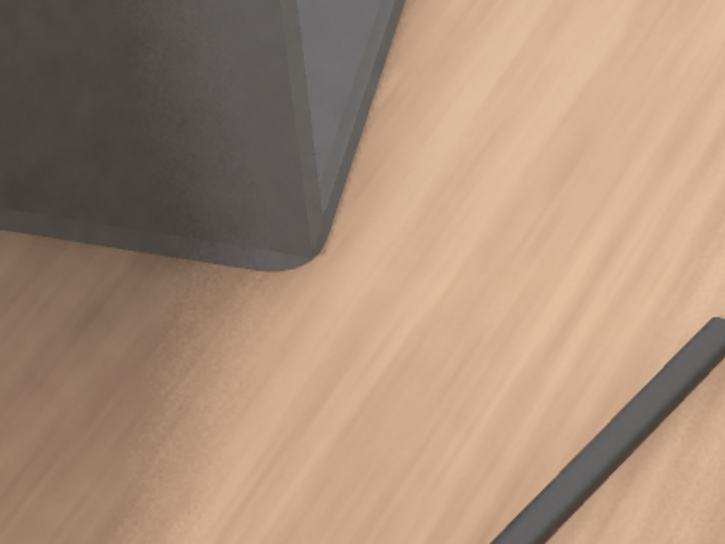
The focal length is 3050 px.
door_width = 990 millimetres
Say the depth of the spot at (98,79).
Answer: 486 millimetres
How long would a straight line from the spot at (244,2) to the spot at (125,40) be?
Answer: 25 millimetres
